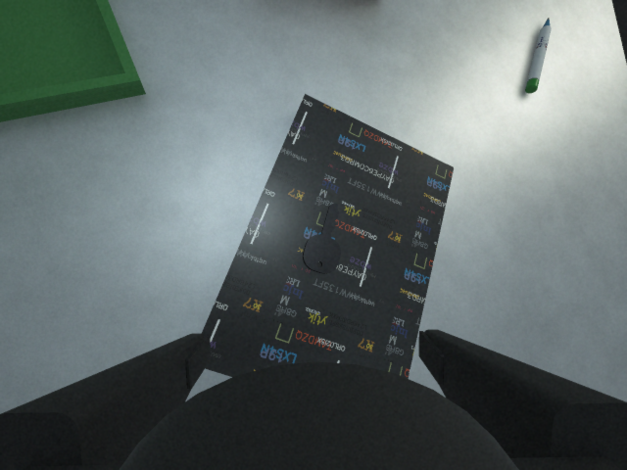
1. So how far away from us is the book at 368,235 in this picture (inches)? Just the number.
8.3
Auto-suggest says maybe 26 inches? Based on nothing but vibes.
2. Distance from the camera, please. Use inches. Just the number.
8.3
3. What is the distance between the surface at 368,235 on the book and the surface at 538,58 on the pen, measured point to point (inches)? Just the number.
11.8
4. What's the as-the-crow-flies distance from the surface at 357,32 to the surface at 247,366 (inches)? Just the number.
11.5
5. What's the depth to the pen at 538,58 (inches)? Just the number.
12.4
